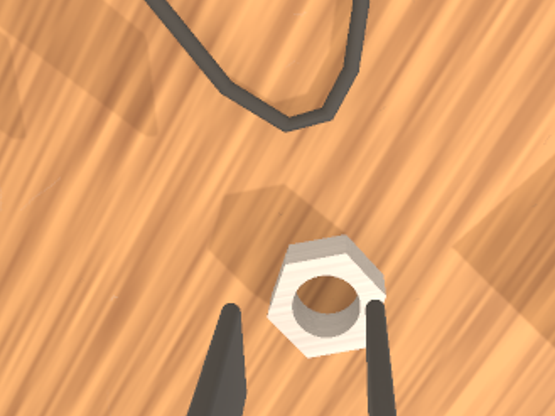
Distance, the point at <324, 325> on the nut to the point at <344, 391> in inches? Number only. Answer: 1
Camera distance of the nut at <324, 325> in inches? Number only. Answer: 8
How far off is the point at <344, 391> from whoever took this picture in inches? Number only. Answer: 8.5
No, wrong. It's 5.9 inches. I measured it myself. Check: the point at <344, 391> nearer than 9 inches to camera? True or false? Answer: True.
